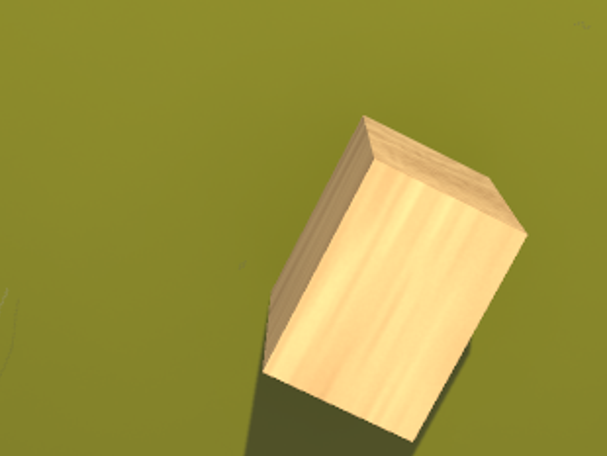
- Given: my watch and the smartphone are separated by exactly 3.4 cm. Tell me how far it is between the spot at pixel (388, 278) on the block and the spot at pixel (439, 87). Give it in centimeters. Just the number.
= 5.5
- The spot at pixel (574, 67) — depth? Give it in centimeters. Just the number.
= 24.5
